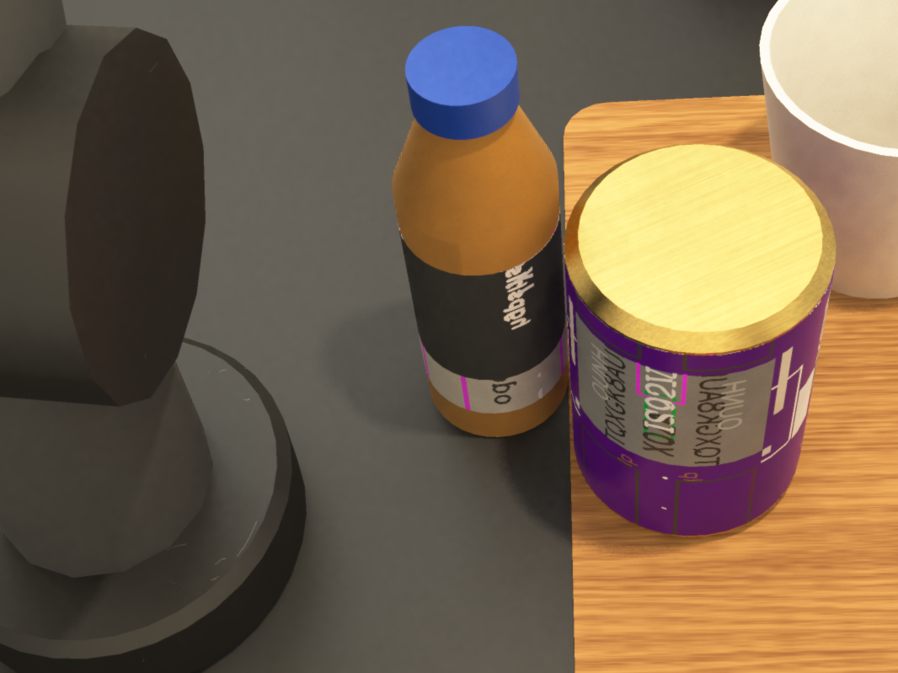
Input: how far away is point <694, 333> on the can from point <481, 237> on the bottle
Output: roughly 69 mm
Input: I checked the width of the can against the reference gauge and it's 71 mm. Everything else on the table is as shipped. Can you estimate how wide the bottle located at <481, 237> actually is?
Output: roughly 47 mm
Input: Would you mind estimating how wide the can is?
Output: 71 mm
